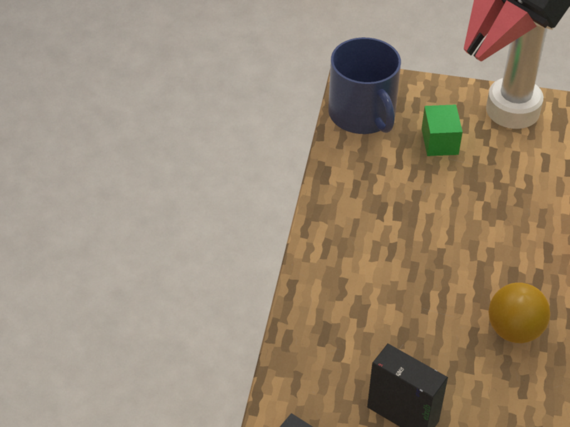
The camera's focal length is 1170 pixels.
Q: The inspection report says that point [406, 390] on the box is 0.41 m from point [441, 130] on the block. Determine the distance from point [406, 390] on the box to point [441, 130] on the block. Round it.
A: 0.41 m
